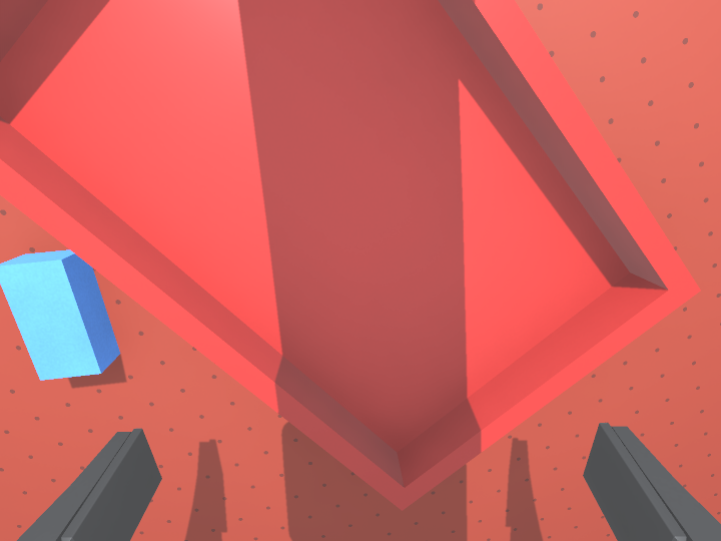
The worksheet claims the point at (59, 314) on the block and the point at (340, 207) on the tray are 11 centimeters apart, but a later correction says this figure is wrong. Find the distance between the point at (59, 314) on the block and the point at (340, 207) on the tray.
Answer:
roughly 8.5 centimeters
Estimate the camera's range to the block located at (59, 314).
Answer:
roughly 11.1 centimeters
